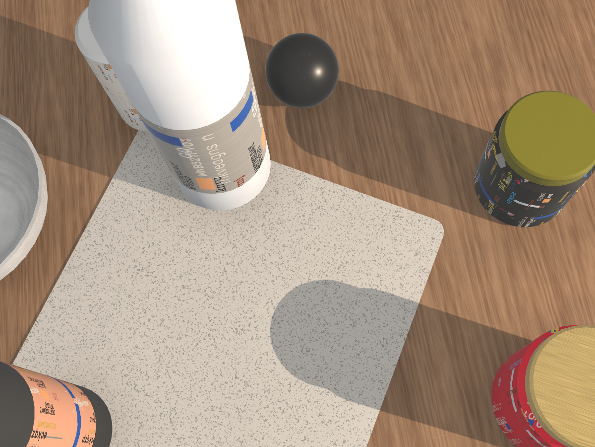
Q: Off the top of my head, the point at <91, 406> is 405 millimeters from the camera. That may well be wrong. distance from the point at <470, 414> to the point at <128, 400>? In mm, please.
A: 278 millimeters.
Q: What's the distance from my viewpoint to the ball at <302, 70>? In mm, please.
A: 586 millimeters.
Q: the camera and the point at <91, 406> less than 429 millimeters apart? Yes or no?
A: No.
